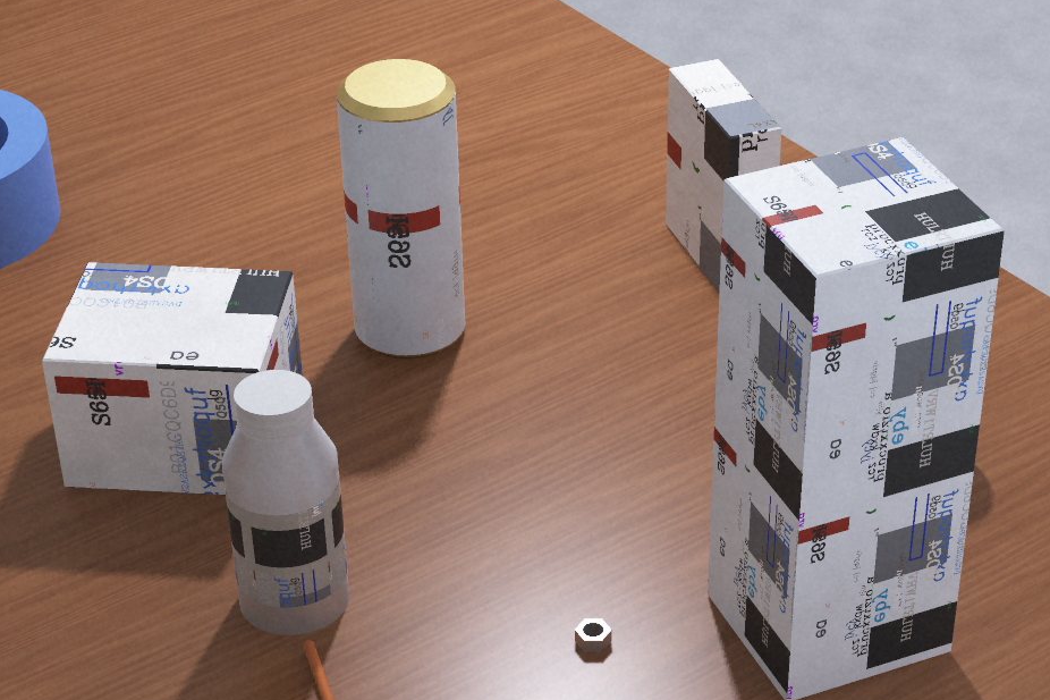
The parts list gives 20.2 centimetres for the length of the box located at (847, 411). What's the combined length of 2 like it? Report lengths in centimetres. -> That comes to 40.4 centimetres.
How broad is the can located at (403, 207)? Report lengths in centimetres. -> 4.9 centimetres wide.
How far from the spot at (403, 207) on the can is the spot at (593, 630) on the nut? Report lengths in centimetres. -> It comes to 21.4 centimetres.
